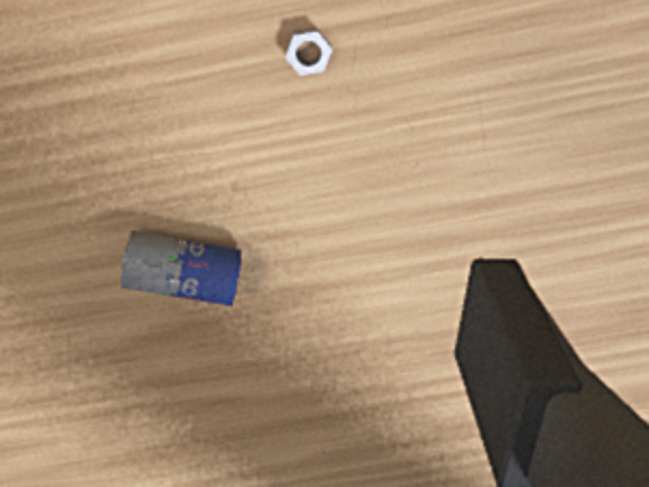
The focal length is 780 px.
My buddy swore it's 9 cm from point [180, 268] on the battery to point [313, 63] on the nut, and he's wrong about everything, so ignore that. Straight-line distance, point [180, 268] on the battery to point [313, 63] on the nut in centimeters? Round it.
10
